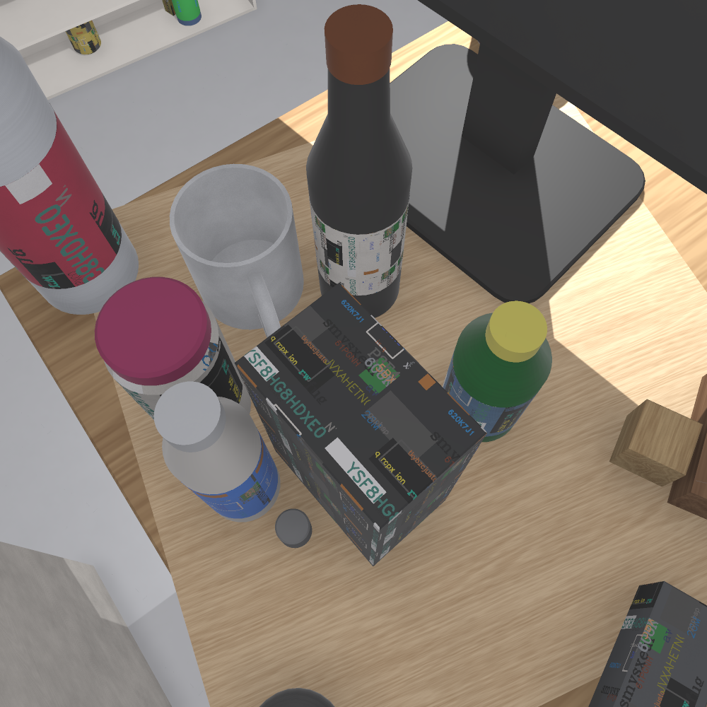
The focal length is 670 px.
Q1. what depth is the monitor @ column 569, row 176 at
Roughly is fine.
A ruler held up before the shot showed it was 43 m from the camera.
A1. I think there's been a mix-up: it looks like 0.53 m, not 43 m.

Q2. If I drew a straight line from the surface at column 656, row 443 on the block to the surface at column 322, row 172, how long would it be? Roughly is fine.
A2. 0.26 m

